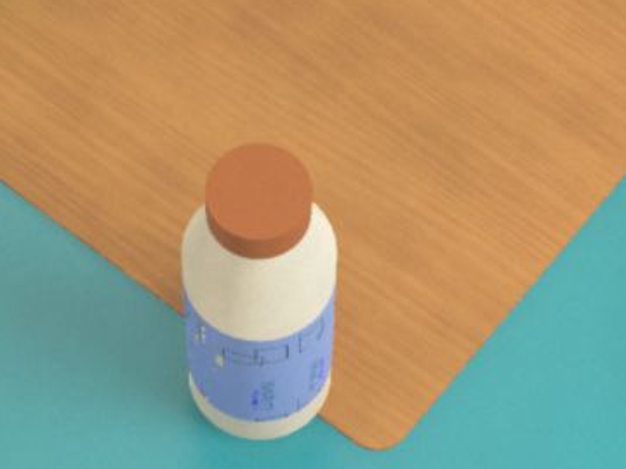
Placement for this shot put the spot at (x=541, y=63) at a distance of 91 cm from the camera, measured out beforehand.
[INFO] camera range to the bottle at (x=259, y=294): 77.6 cm.
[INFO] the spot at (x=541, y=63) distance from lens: 91 cm.
